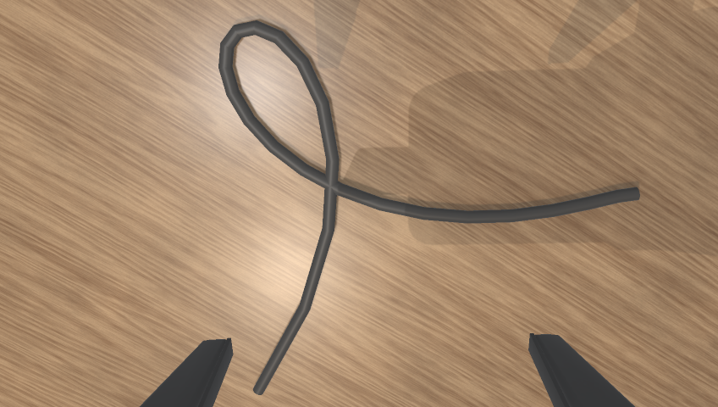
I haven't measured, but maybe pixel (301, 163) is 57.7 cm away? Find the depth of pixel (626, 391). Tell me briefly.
Close to 27.9 cm.
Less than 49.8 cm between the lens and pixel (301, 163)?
yes
